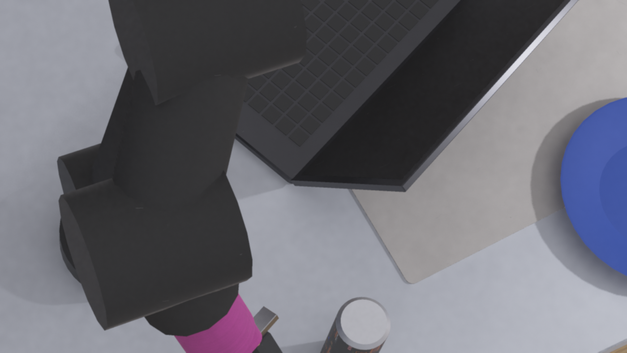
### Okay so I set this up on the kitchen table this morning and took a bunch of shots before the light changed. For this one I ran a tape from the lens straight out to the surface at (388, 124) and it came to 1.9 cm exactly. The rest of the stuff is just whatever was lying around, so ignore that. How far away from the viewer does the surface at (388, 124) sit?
I think there's been a mix-up: it looks like 1.88 m, not 1.9 cm.

